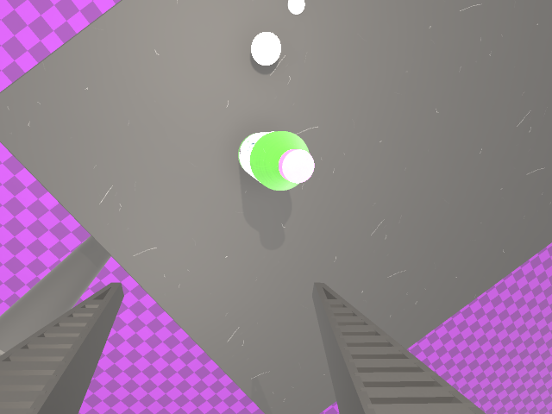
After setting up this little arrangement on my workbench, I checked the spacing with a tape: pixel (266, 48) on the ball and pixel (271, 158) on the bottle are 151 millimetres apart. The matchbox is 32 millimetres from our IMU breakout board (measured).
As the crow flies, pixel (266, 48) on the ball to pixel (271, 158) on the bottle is 151 millimetres.
